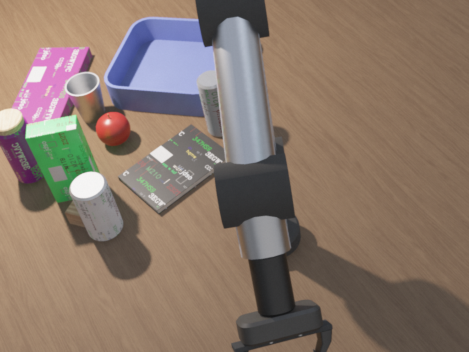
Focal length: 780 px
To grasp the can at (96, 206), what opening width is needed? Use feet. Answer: It measures about 0.2 ft.
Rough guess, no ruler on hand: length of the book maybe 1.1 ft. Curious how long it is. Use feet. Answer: 0.6 ft or so.
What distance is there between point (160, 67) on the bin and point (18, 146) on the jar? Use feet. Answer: Estimated: 1.3 ft.
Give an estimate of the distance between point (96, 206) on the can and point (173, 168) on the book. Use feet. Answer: Straight line: 0.7 ft.
